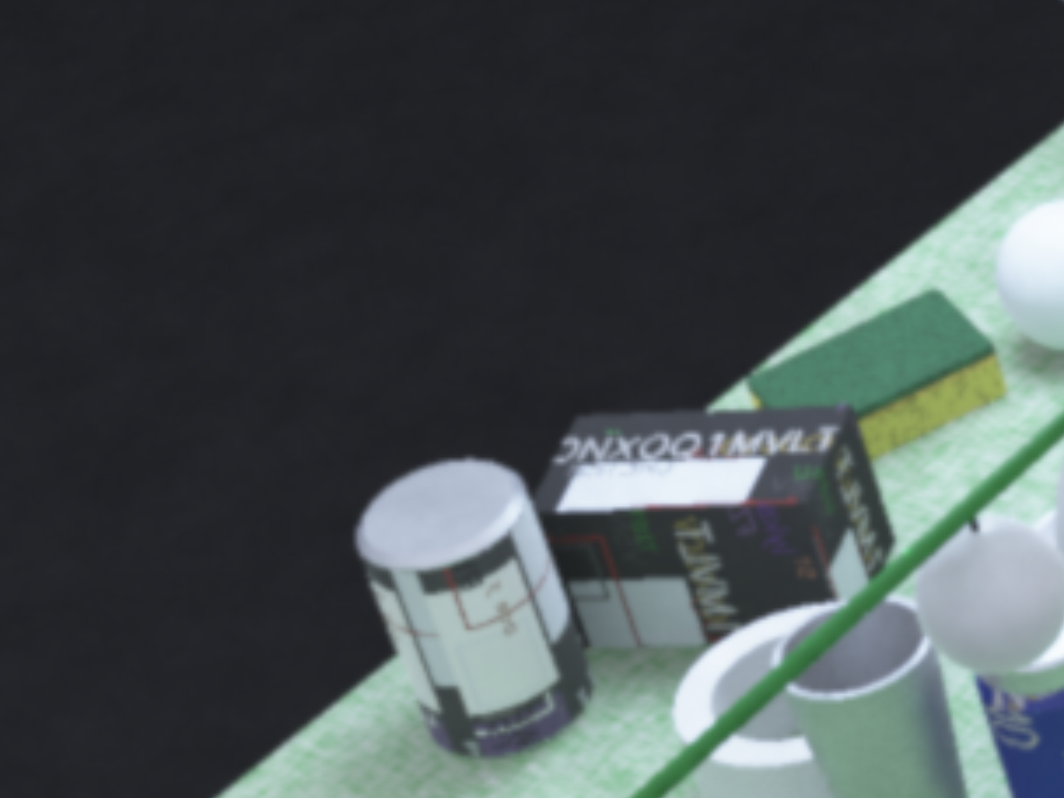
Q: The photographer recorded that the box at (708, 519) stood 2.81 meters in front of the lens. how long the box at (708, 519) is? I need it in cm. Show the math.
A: Depth ≈ 281.0 cm, as given
Edges: (545, 534), (888, 519)
Size in pixels = sqrt((888 - 545)^2 + (534 - 519)^2) = 343 px
Focal length ≈ 6560 px
True size = depth * size in pixels / focal length = 281.0 * 343 / 6560 = 14.7 cm
